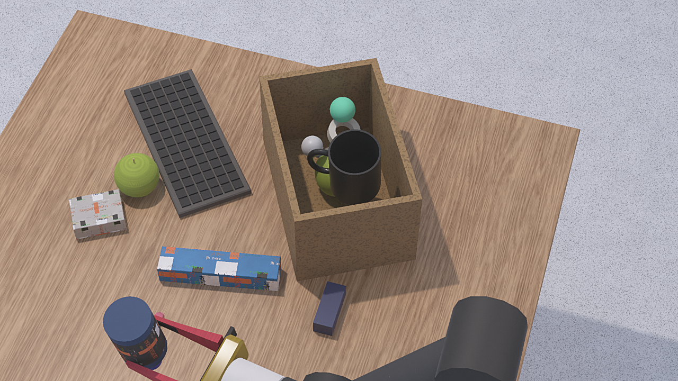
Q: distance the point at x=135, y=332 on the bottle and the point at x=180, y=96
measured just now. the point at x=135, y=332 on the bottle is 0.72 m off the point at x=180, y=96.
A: 0.72 m
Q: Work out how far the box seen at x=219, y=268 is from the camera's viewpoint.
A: 1.94 m
